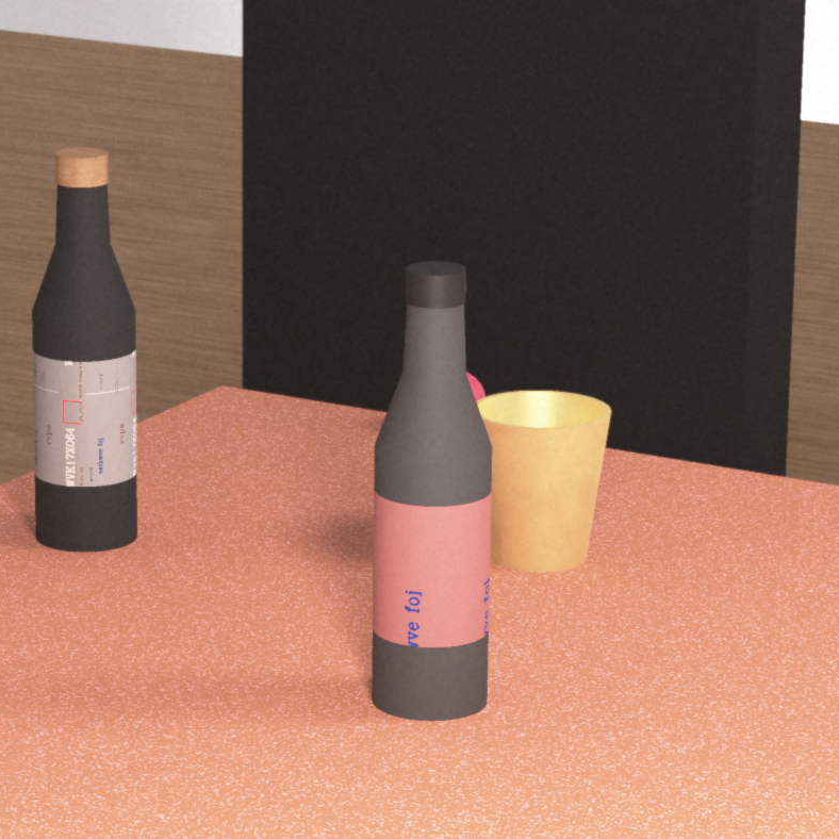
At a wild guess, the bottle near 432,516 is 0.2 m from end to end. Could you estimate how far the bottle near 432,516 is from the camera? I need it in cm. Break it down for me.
Actual size: about 23.6 cm
Endpoints: (429, 720), (435, 261)
Size in the image = sqrt((435 - 429)^2 + (720 - 261)^2) = 459 px
Focal length: about 3680 px
Depth = focal length * actual size / size in the image = 3680 * 23.6 / 459 = 189.2 cm
